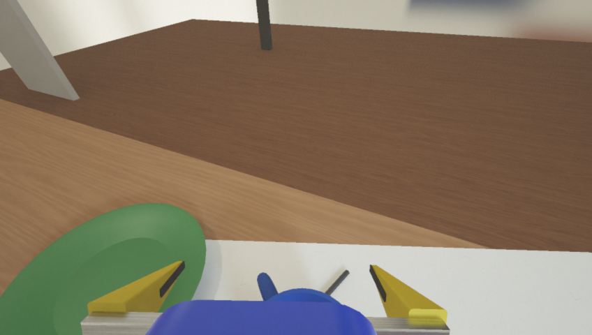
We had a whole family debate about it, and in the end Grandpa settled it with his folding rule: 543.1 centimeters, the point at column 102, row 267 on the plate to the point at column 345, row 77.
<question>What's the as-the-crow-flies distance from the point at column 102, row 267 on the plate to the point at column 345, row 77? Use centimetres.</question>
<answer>543.1</answer>
